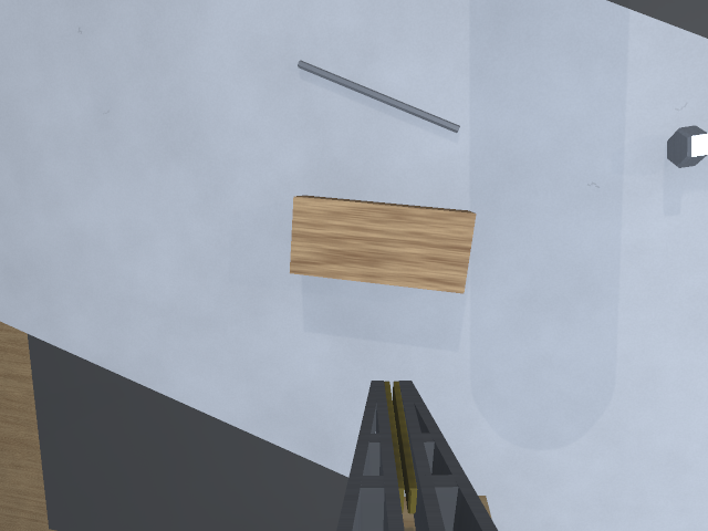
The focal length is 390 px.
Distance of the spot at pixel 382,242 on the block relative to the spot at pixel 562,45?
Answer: 10 cm
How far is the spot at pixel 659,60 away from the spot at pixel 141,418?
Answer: 28.2 cm
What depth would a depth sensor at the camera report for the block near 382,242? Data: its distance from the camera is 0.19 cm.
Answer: That 0.19 cm doesn't fit this picture. I'd estimate 15.1 cm.
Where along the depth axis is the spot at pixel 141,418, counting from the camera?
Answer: 20.5 cm
